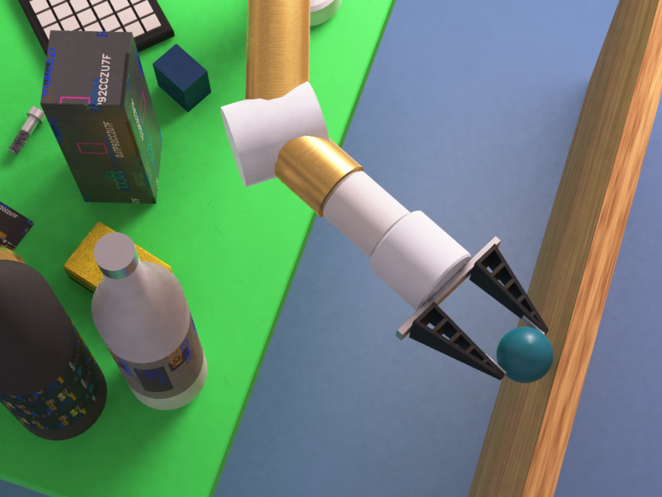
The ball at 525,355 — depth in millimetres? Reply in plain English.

The scene depth at the ball at 525,355 is 864 millimeters.

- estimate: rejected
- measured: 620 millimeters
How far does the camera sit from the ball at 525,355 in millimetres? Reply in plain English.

The distance between the lens and the ball at 525,355 is 620 millimeters.

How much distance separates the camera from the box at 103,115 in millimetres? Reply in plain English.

The distance between the lens and the box at 103,115 is 767 millimeters.

